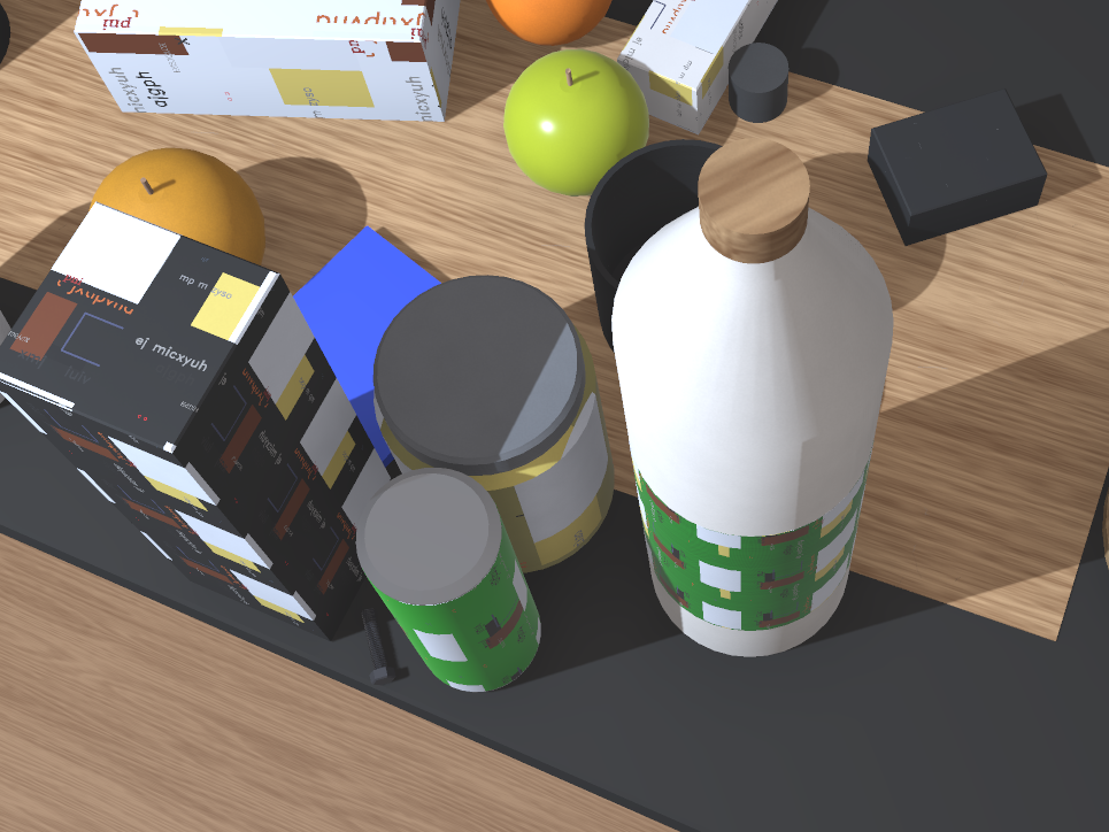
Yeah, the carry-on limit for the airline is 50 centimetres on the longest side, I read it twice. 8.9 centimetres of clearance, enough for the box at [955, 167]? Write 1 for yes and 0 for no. 1
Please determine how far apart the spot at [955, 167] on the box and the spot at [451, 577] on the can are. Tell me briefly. It comes to 32.9 centimetres.
